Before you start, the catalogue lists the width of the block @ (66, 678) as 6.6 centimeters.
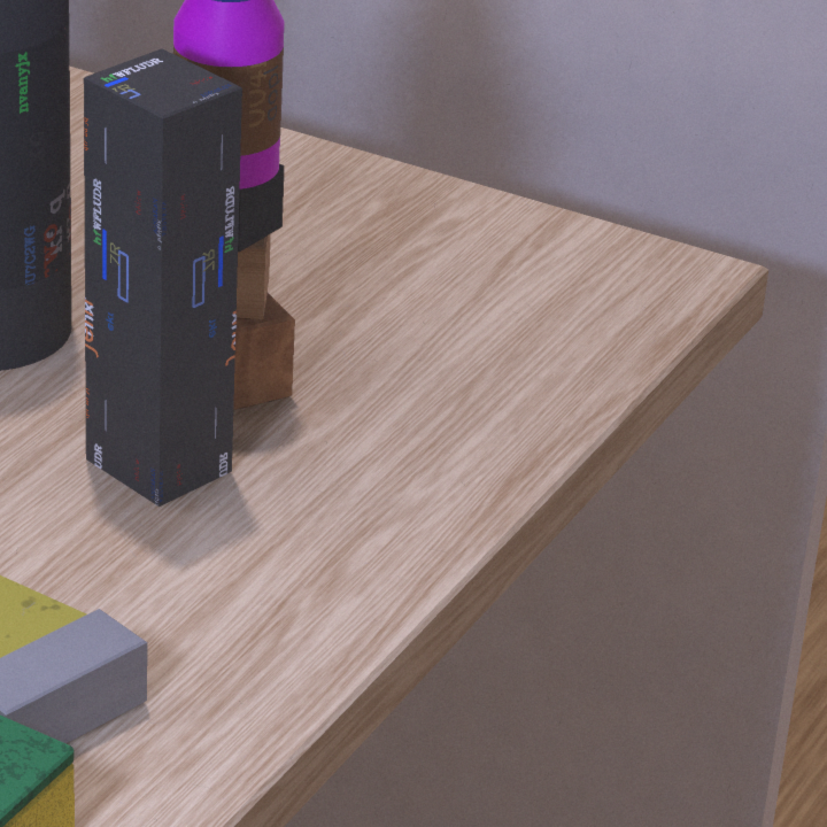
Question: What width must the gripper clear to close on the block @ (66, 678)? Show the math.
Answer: True size ≈ 6.6 cm (as stated)
There's nothing to calculate: the width is 6.6 cm.
